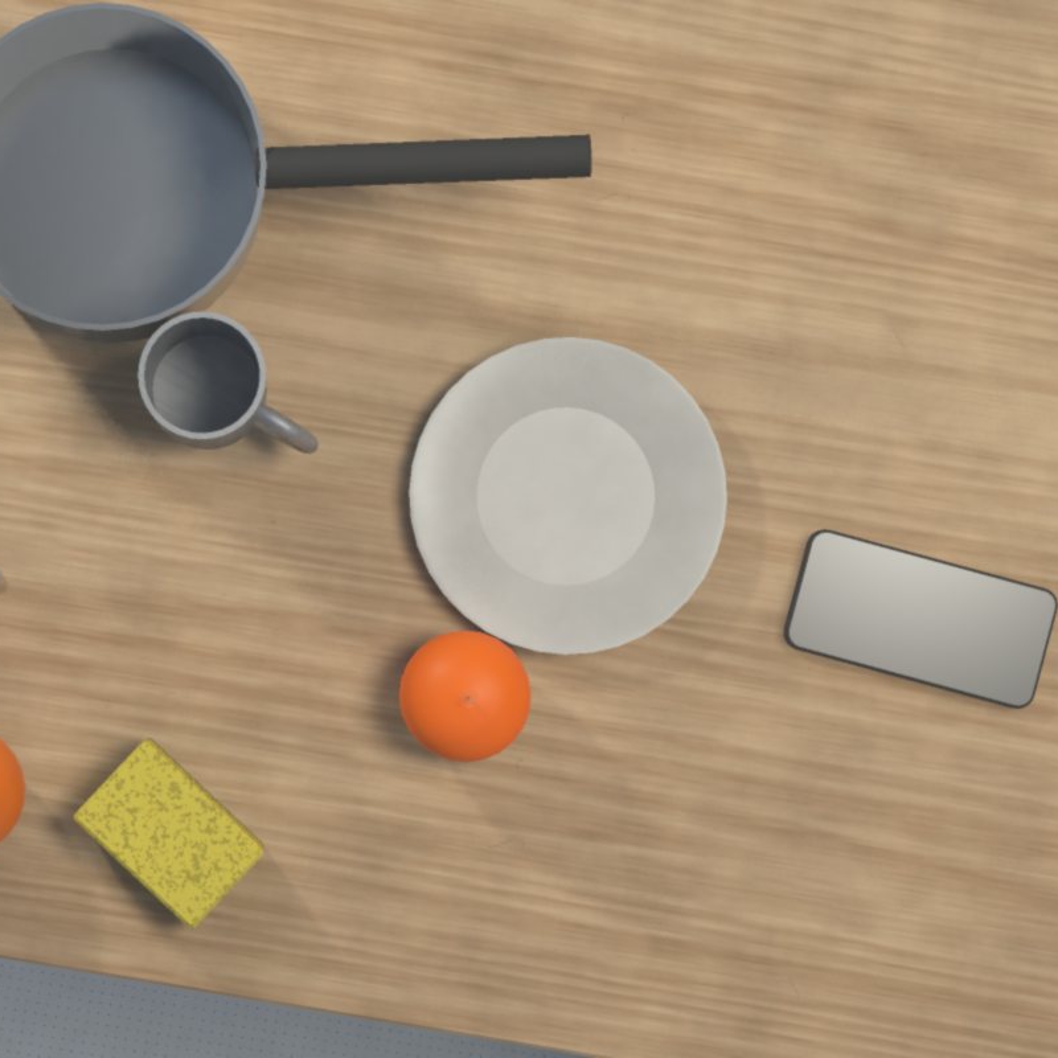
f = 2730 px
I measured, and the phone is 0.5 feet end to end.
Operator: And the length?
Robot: 0.5 feet.
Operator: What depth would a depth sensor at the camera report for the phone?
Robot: 5.3 feet.
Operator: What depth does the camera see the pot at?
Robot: 5.3 feet.
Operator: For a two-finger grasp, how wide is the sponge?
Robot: 0.2 feet.
